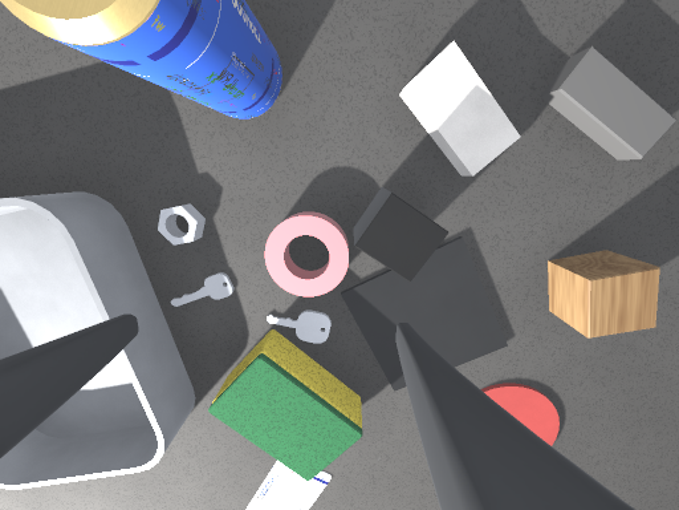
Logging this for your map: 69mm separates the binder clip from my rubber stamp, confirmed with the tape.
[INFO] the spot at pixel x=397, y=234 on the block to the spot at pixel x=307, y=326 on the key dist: 116mm
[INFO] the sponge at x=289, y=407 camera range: 220mm
